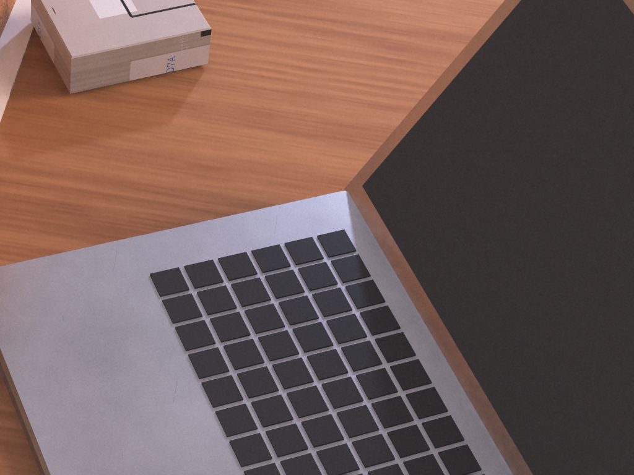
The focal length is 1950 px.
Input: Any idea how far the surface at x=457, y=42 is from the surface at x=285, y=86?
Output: ~11.7 centimeters.
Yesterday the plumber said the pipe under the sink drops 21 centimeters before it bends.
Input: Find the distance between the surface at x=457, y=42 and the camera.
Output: ~119 centimeters.
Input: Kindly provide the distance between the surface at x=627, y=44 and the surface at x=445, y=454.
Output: ~21.9 centimeters.
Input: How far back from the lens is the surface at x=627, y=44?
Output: ~95.3 centimeters.
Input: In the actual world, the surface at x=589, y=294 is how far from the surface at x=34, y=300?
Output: ~27.9 centimeters.
